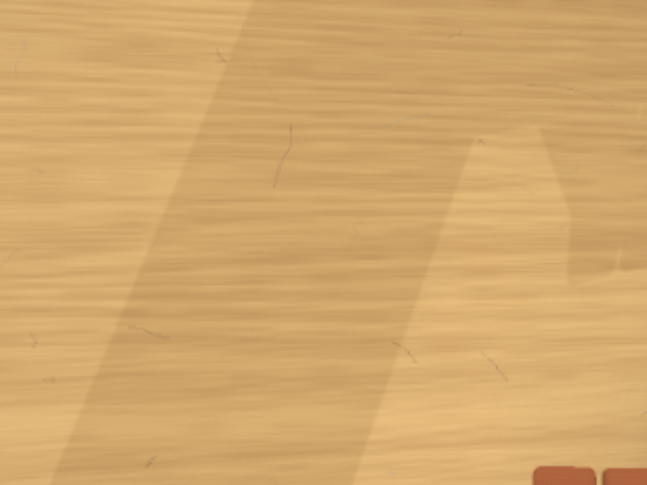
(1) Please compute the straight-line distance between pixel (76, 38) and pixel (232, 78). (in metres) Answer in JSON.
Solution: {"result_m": 0.034}
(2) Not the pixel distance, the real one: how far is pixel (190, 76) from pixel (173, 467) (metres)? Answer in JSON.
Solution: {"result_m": 0.085}
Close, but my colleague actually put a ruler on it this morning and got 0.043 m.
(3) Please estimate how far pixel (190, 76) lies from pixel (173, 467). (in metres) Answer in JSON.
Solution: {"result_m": 0.043}
